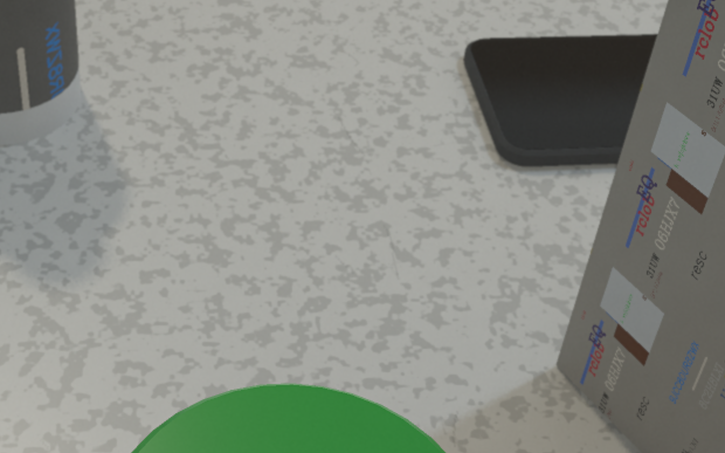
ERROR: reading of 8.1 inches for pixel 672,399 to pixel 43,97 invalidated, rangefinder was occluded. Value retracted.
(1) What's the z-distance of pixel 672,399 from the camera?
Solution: The camera is 14.2 inches from pixel 672,399.
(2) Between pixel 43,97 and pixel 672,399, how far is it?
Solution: The distance is about 9.6 inches.
